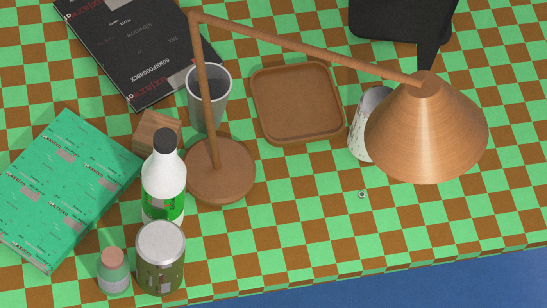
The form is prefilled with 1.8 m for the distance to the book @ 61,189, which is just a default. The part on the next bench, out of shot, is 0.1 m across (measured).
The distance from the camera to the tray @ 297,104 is 1.7 m.
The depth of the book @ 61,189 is 1.57 m.
